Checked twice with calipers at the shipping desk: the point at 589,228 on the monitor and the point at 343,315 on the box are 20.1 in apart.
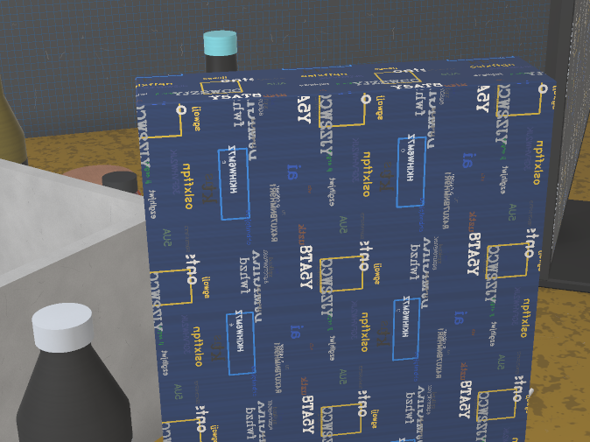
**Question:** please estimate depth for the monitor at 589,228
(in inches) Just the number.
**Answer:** 35.3

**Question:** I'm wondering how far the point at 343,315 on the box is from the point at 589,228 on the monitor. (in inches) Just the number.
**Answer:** 20.1

